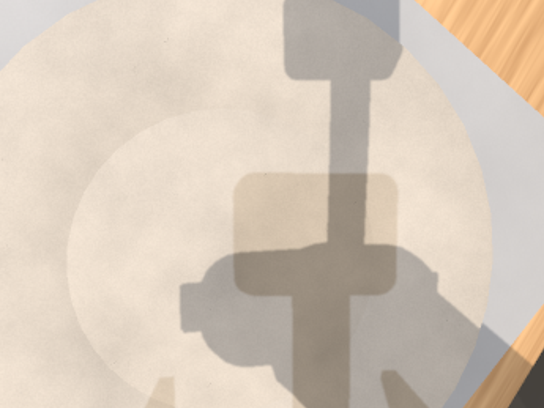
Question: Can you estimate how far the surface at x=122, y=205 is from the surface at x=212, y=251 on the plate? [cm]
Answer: 4.1 cm.

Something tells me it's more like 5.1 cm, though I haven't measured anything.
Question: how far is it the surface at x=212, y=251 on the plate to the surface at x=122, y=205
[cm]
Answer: 4.1 cm.

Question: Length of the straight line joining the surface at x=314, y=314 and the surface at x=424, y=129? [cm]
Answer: 8.9 cm.

